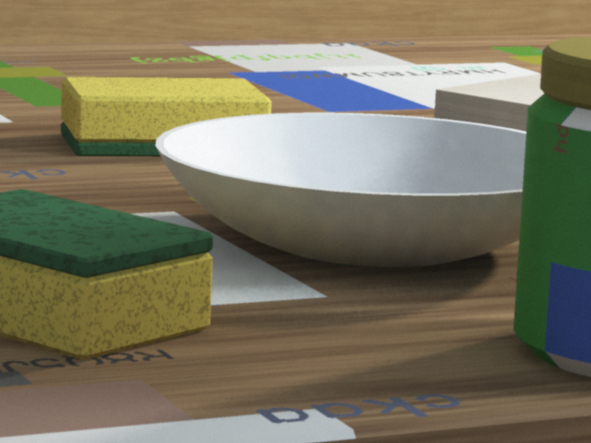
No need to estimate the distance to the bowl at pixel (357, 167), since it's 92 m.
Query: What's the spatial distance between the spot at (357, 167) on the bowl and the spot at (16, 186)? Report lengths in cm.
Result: About 14 cm apart.
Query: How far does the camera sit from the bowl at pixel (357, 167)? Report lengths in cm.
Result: It looks closer to 91.7 cm, so I'd double-check that 92 m.
